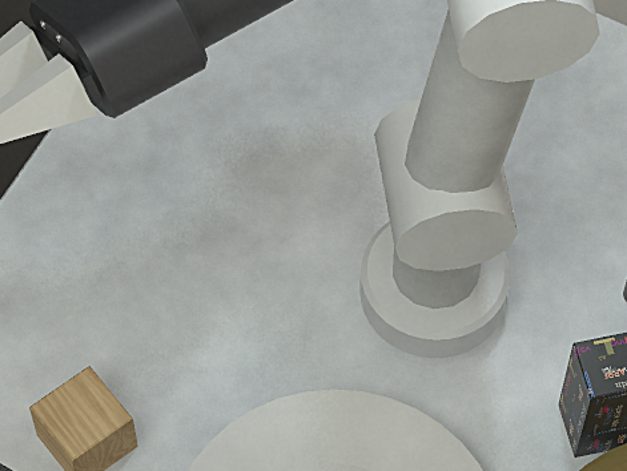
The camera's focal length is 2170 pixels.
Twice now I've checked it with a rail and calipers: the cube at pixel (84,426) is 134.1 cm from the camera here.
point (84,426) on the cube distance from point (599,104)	43.3 cm
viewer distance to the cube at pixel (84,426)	134.1 cm
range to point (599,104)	150.9 cm
